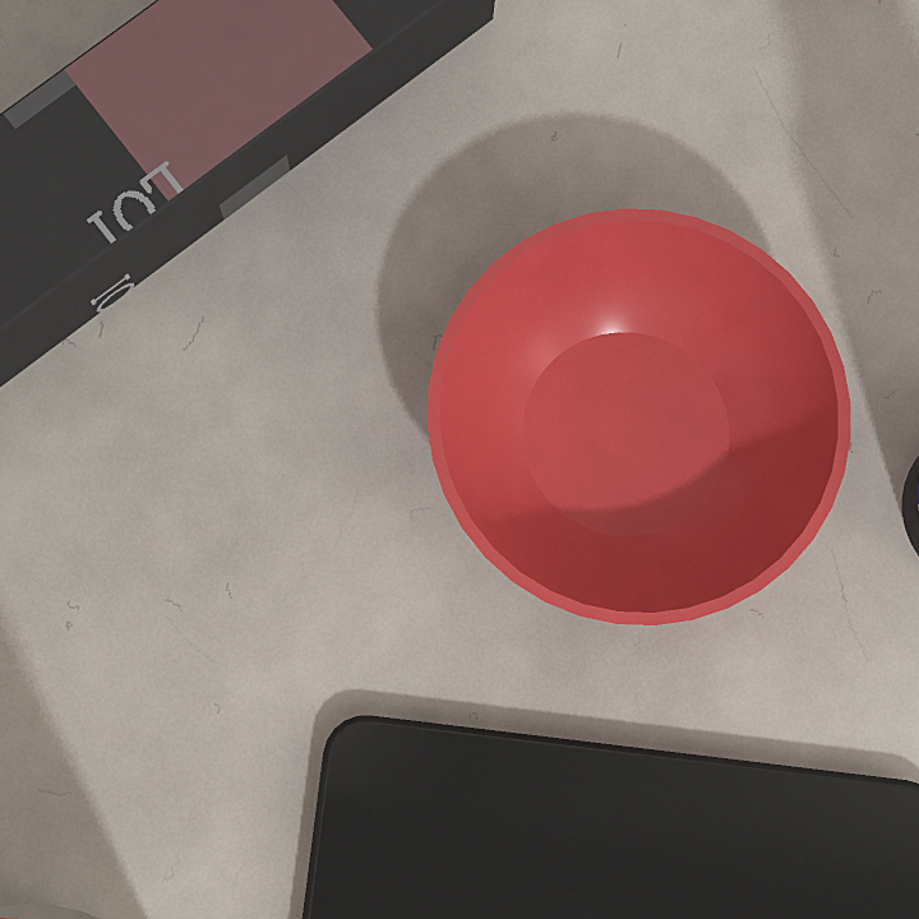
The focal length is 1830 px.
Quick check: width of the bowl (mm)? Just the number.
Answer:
101
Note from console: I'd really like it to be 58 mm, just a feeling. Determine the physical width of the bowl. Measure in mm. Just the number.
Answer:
101
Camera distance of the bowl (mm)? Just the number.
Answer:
466
